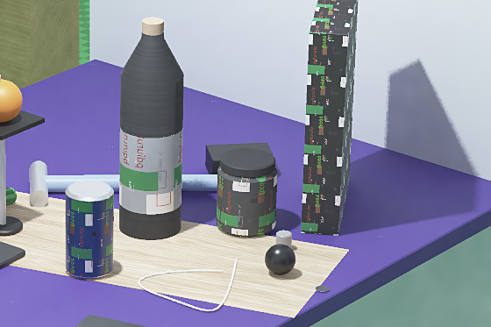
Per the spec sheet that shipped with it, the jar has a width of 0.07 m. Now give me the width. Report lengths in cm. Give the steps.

Actual span = 7.0 cm (from the question)
No estimate is needed, so the answer is 7.0 cm.
